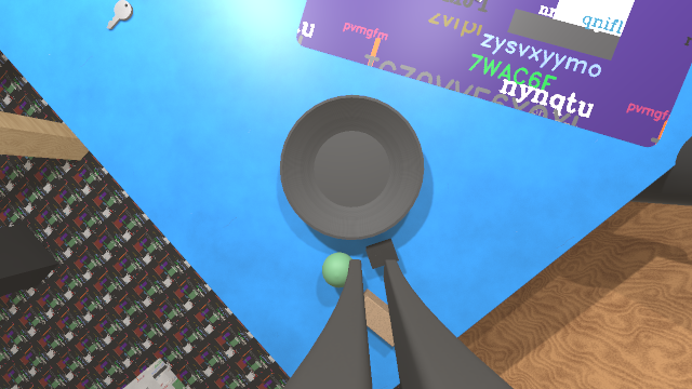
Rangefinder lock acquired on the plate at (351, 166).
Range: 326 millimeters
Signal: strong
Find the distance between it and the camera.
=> I'll go with the given 326 millimeters.
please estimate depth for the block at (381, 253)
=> It's 313 millimeters away.
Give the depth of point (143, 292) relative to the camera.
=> The camera is 1419 millimeters from point (143, 292).
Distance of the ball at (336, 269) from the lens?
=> That's 296 millimeters.
